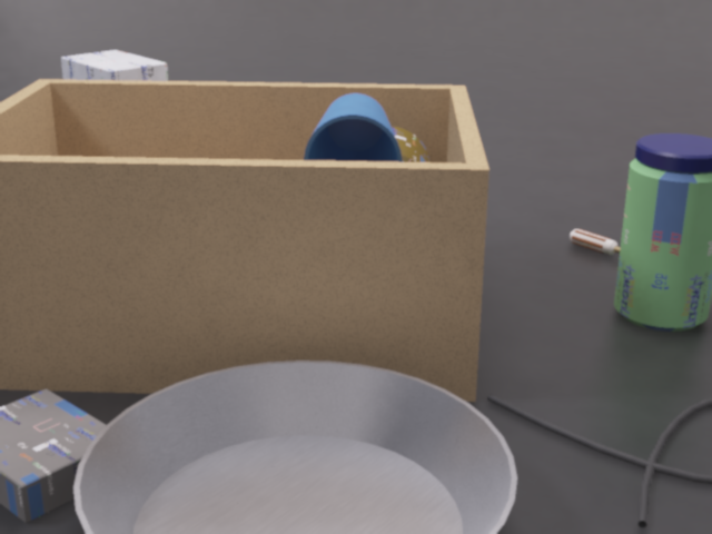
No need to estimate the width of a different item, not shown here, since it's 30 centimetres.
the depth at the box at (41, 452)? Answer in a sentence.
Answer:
The box at (41, 452) sits about 59.3 centimetres away.
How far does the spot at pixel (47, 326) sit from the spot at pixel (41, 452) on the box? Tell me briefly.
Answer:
12.6 centimetres or so.
